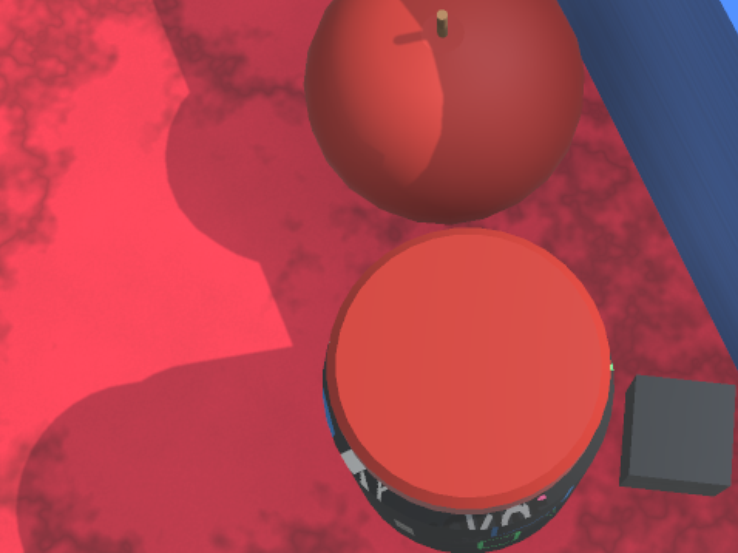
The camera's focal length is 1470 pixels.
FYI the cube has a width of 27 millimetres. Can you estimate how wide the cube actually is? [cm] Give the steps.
True span ≈ 2.7 cm (as stated)
There's nothing to calculate: the width is 2.7 cm.
